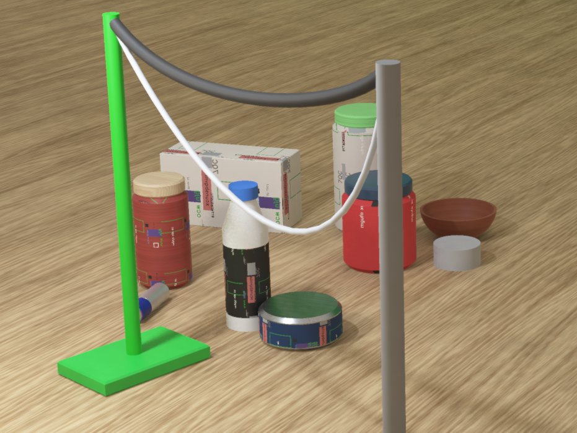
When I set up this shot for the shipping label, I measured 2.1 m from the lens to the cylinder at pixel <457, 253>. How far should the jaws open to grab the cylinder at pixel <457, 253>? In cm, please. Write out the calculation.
Distance from the camera ~ 210.0 cm, as given
Edge pixels: (433, 253), (480, 253)
Size in the image = 480 - 433 = 47 px
Focal length ~ 1580 px
True size = distance from the camera * size in the image / focal length = 210.0 * 47 / 1580 = 6.2 cm
